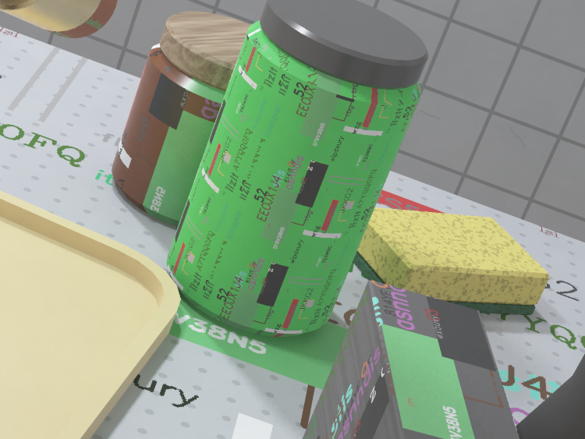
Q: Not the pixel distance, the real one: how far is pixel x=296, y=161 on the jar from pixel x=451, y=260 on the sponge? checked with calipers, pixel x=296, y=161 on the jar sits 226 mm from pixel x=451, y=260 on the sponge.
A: 226 mm
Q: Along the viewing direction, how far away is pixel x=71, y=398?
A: 966 mm
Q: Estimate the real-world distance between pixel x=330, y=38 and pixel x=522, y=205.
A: 698 mm
